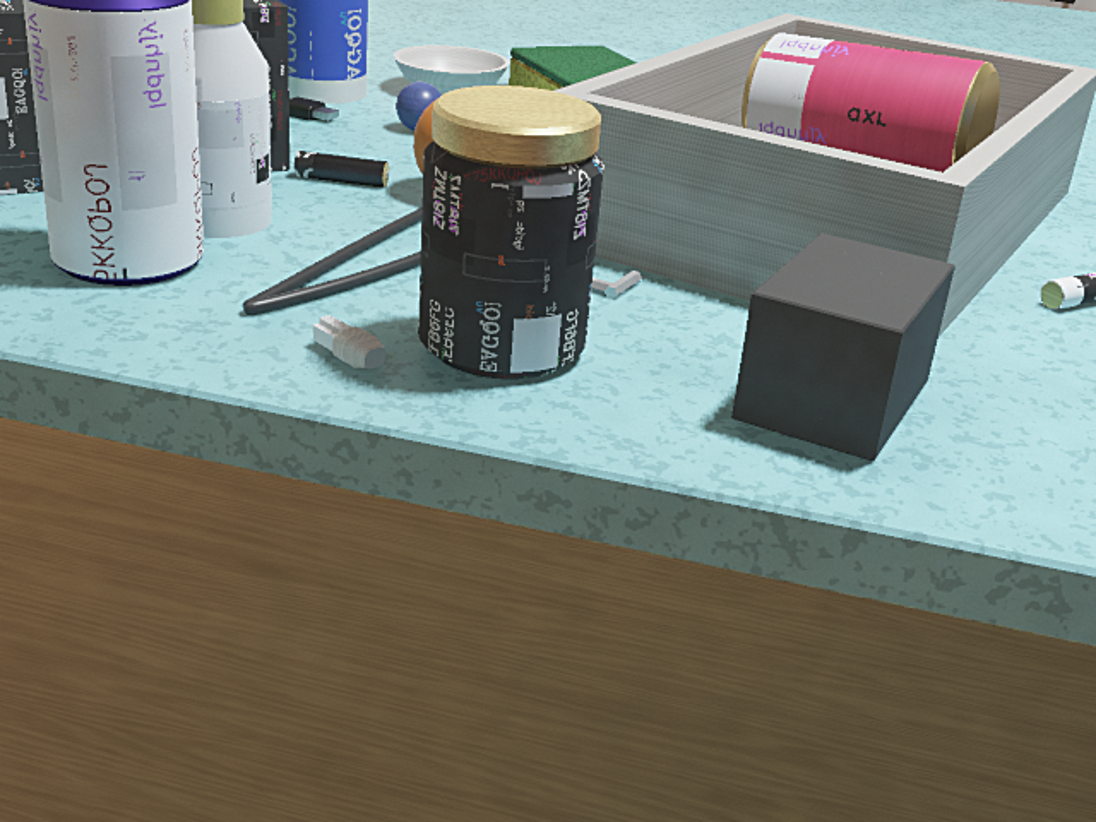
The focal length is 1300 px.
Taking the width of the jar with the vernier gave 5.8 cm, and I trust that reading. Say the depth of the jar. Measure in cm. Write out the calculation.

True size = 5.8 cm (given)
Endpoints: (421, 229), (596, 235)
Size in the image = sqrt((596 - 421)^2 + (235 - 229)^2) = 175 px
Depth = focal length * true size / size in the image = 1300 * 5.8 / 175 = 43.1 cm
